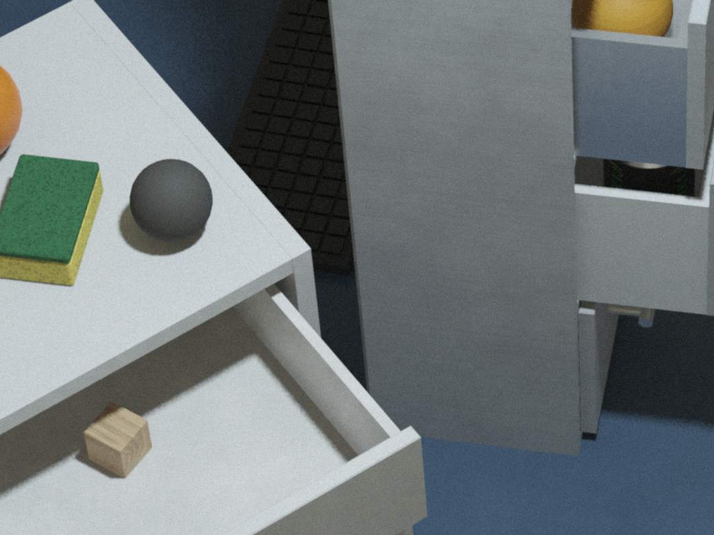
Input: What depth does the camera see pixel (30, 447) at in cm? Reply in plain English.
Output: Looks like 246 centimetres.
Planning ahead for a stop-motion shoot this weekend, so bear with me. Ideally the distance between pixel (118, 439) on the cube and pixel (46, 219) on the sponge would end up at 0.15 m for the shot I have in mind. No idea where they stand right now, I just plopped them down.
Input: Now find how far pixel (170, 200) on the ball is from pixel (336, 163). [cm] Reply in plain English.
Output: Estimated: 52 centimetres.
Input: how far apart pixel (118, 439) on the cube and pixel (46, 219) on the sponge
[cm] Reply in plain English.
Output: 16 centimetres
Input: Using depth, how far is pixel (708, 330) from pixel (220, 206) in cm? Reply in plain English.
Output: That's roughly 51 centimetres.
